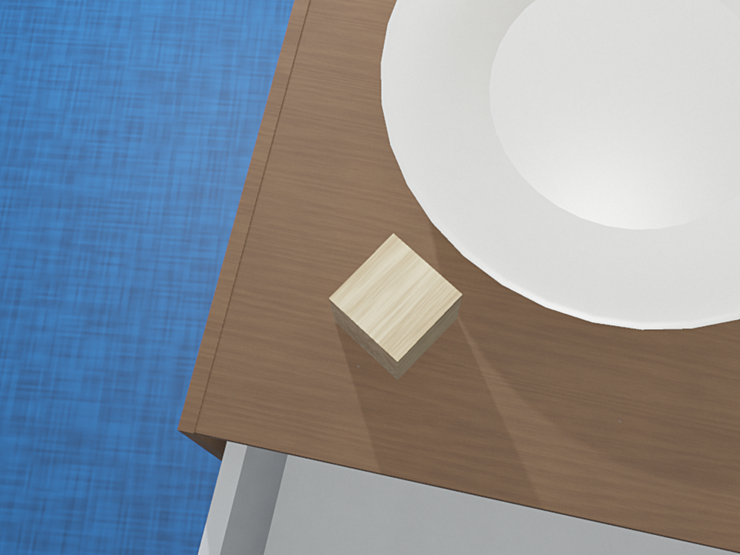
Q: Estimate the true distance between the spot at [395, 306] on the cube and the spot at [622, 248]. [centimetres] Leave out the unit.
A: 8.9
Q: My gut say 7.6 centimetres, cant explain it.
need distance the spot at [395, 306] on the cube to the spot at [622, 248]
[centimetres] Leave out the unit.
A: 8.9
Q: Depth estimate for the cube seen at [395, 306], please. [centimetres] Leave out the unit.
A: 33.7
